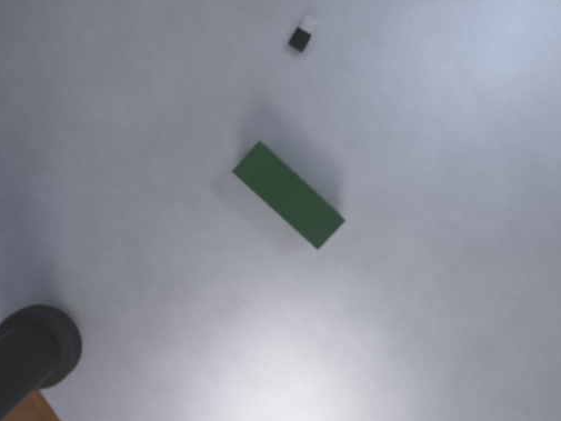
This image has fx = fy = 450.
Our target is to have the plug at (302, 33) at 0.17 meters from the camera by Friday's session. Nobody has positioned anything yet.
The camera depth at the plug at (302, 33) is 0.442 meters.
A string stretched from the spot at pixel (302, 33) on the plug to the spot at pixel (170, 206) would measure 0.22 meters.
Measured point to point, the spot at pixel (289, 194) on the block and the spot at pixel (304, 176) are 0.059 meters apart.
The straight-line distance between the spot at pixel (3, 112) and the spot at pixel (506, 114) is 0.515 meters.
